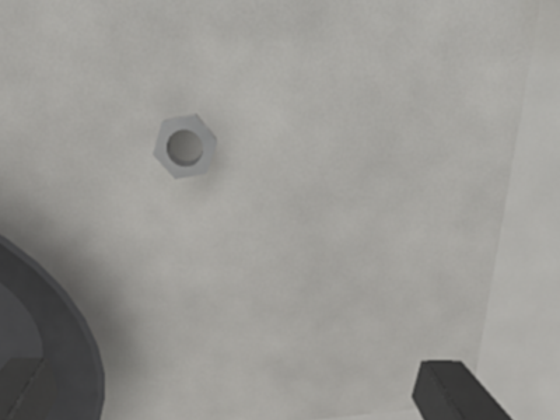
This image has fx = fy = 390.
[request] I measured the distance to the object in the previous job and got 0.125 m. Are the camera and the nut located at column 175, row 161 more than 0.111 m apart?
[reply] yes
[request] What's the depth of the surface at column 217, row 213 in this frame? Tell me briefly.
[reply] Somewhere near 0.151 m.
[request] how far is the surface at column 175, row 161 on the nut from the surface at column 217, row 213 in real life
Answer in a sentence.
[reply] They're about 0.027 m apart.
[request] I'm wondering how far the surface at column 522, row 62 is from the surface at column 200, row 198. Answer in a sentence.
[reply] It's about 0.119 m.
